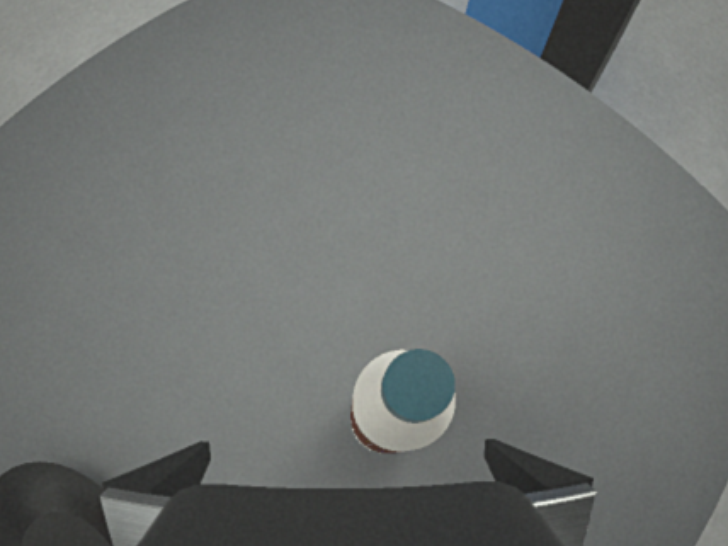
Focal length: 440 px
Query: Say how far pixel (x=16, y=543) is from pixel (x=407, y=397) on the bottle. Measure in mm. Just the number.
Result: 361
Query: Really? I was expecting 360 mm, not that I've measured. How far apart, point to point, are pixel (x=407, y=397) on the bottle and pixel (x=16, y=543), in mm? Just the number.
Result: 361
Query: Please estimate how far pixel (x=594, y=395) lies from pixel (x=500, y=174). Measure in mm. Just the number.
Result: 223
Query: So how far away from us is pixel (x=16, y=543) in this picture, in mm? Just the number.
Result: 237
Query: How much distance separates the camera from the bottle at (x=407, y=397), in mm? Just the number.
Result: 172
